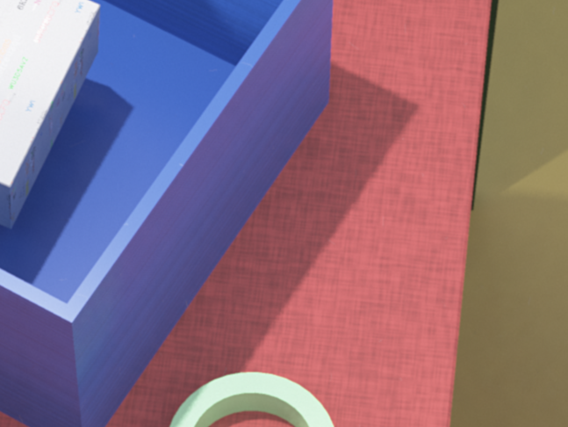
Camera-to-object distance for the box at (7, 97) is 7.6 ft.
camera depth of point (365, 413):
7.7 ft.
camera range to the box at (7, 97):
7.6 ft.
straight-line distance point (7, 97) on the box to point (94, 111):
0.5 ft.
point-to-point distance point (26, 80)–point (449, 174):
1.1 ft.
